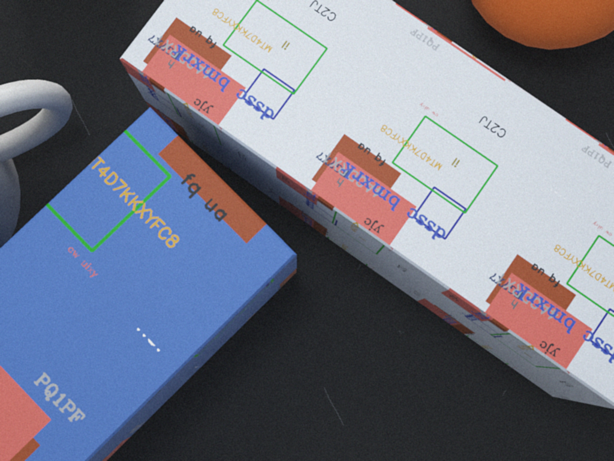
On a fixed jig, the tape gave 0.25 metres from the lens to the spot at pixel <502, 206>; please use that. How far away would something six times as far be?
1.5 metres.
